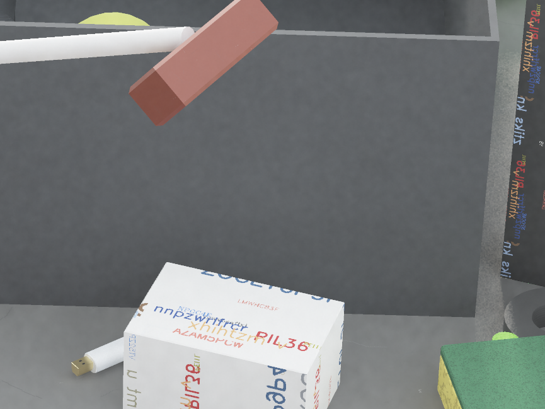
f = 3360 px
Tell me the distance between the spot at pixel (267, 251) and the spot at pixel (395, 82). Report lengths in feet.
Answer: 0.5 ft
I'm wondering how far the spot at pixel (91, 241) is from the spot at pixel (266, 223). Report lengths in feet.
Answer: 0.4 ft
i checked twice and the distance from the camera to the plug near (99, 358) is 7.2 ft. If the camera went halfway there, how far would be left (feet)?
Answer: 3.6 ft
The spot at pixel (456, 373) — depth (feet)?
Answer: 7.1 ft
